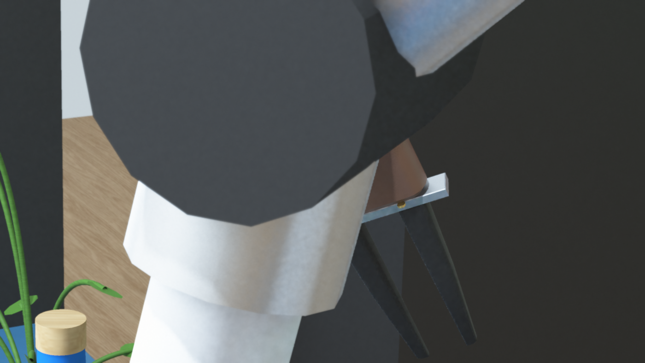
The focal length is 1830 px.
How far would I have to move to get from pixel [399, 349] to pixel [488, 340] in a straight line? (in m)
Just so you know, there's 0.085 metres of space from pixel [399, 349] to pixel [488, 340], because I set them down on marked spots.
0.085 metres
